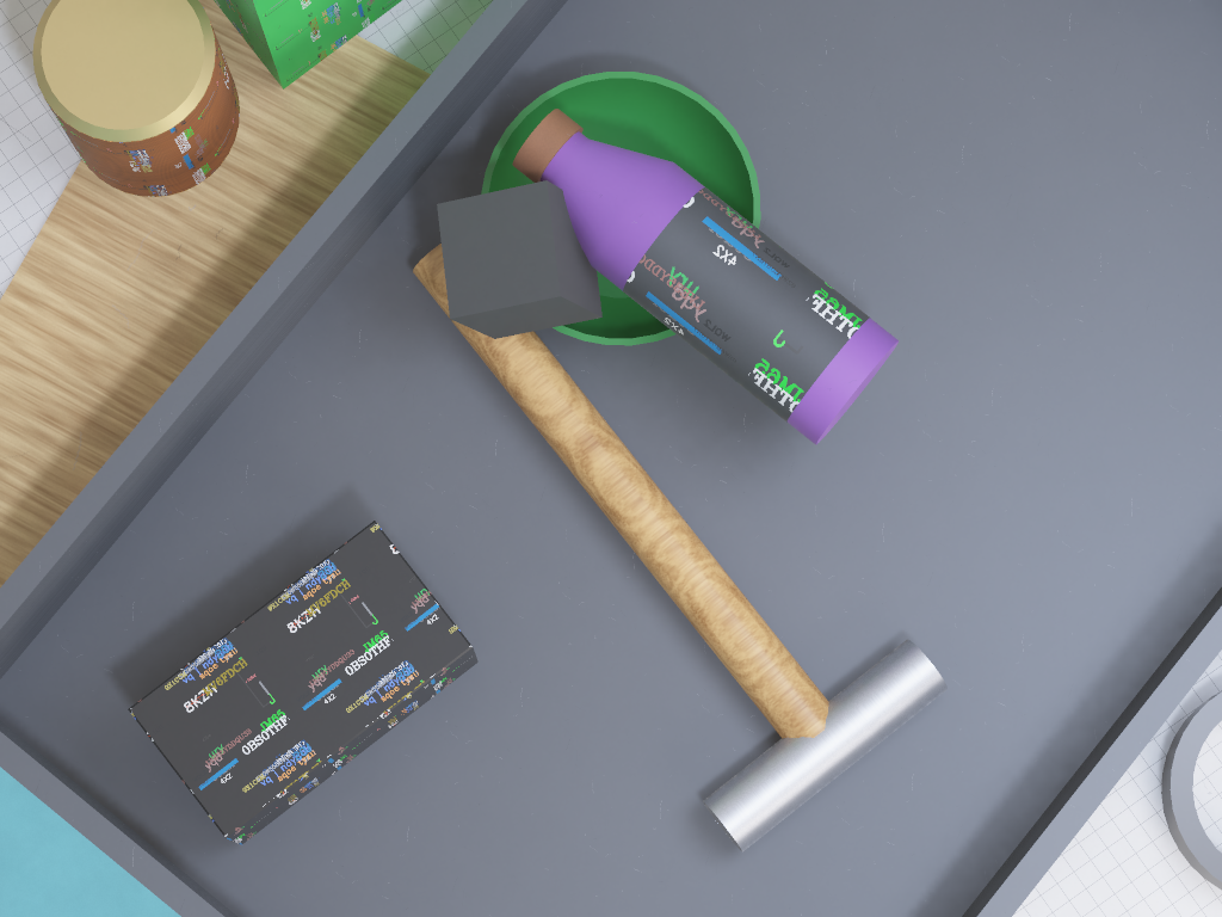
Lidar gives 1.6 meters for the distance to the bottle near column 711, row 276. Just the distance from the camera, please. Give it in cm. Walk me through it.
Distance = 160.0 cm (given)
There's nothing to calculate: the depth is 160.0 cm.
